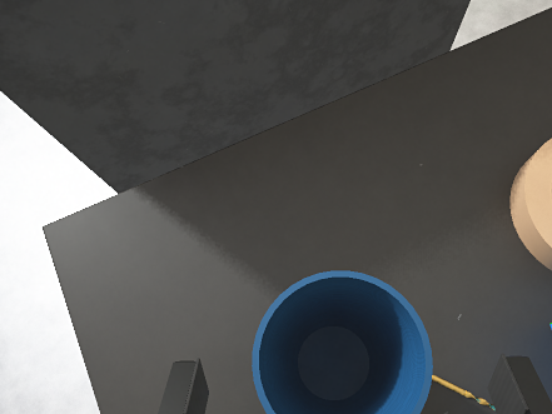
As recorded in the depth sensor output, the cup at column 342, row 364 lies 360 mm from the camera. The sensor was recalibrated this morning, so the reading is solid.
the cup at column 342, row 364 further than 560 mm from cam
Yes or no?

no

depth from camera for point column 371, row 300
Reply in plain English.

Measured from the camera, point column 371, row 300 is 271 mm away.

